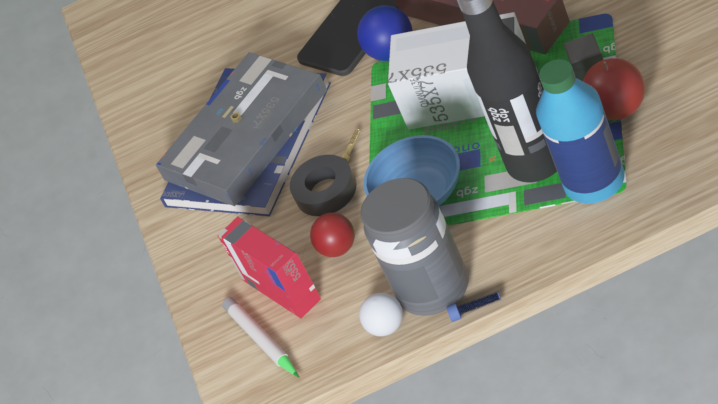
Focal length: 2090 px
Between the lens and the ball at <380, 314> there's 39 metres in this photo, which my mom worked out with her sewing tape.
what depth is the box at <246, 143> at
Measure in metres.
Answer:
2.1 metres.
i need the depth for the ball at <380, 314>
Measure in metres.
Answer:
Roughly 1.9 metres. The 39 metres figure must have the wrong number or unit.
